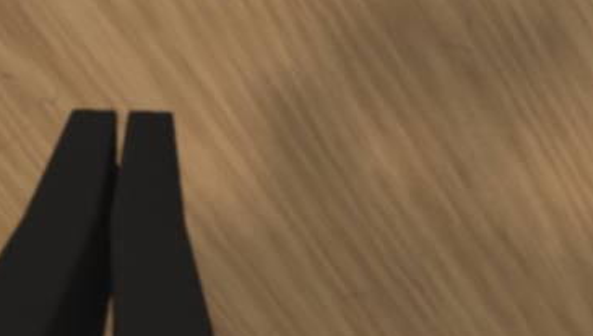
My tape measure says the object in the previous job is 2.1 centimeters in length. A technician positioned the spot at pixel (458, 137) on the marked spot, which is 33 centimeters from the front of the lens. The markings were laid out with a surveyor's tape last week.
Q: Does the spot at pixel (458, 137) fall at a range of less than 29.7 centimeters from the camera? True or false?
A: False
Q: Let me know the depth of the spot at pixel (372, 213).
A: 34.1 centimeters
